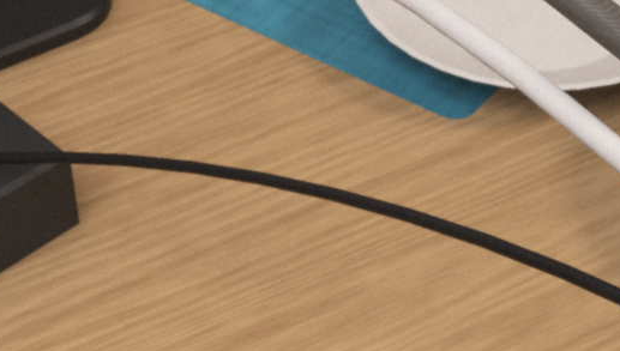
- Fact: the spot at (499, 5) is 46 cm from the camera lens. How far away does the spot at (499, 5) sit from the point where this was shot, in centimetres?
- 46 cm.
